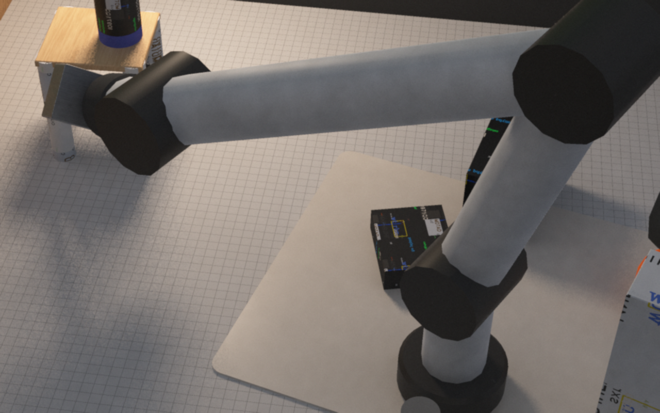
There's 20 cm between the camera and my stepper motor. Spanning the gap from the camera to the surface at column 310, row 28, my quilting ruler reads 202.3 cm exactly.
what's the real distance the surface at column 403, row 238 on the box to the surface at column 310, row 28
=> About 54.3 cm
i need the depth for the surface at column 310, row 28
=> 202.3 cm
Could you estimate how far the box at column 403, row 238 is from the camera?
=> About 161.3 cm
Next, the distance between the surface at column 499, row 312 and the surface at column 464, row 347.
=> About 19.6 cm
